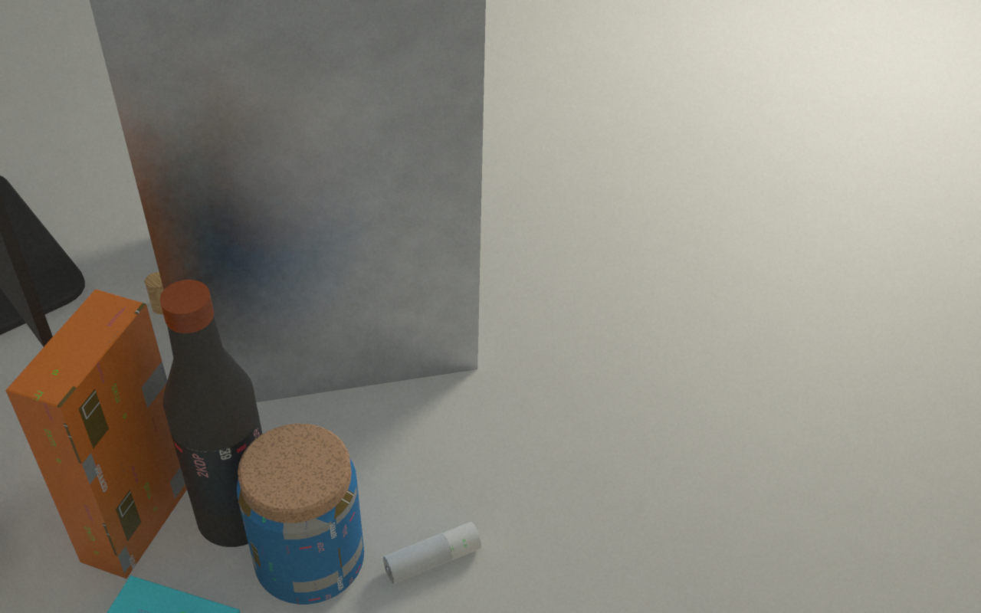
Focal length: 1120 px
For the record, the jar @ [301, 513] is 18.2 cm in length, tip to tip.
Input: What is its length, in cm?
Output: 18.2 cm end to end.
